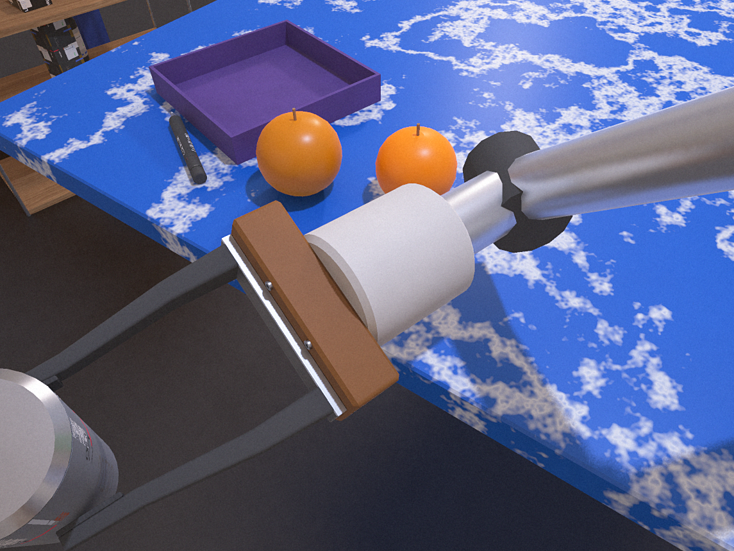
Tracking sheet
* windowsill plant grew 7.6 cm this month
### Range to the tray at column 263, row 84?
62.5 cm

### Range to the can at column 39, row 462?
17.3 cm

